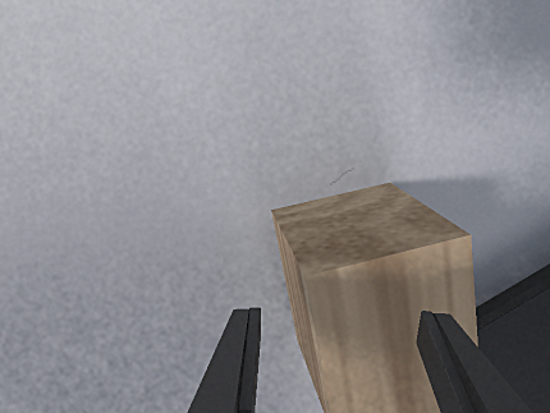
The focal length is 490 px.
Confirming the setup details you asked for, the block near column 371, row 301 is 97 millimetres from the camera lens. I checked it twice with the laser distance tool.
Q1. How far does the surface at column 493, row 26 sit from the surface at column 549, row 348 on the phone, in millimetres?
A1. 100 millimetres.

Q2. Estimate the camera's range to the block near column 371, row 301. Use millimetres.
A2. 97 millimetres.

